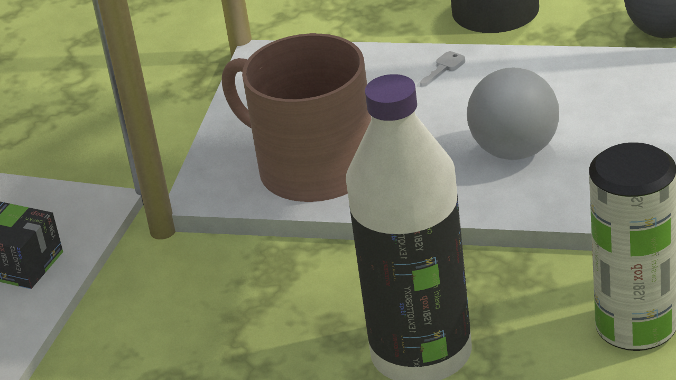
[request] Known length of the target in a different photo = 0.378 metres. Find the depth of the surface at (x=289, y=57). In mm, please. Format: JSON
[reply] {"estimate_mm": 1360}
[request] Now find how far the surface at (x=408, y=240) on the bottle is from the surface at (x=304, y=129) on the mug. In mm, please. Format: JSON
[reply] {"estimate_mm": 201}
